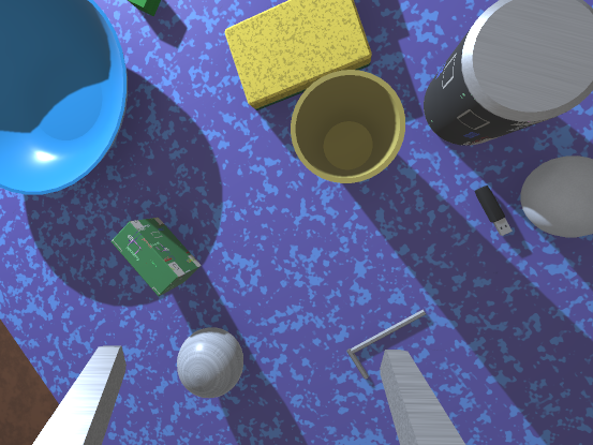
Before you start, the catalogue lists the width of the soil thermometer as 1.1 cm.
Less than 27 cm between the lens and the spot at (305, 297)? no
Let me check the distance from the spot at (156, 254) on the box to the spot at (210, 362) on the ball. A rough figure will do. 10 cm
